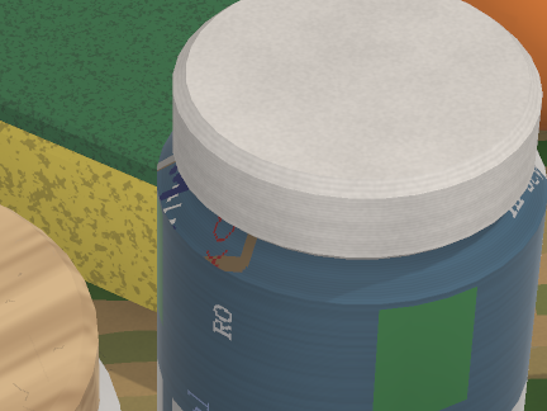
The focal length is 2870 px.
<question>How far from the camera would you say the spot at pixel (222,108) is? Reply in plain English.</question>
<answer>In camera coordinates, the spot at pixel (222,108) has a depth of 17 inches.</answer>
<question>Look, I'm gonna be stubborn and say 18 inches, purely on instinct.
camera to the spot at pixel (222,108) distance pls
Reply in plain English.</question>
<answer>Measured from the camera, the spot at pixel (222,108) is 17 inches away.</answer>
